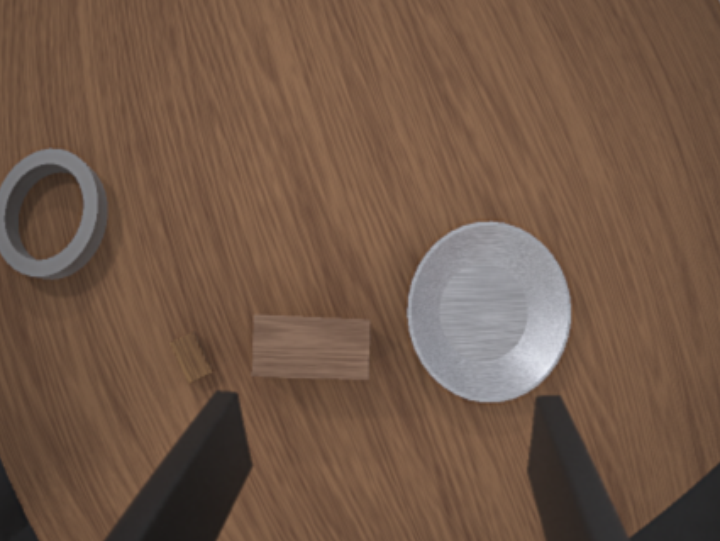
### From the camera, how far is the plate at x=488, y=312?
around 395 mm

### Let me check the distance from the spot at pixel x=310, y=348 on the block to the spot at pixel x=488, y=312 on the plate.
around 160 mm

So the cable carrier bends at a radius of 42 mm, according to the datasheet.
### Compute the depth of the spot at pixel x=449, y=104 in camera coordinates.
around 414 mm

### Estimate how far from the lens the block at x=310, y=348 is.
around 322 mm

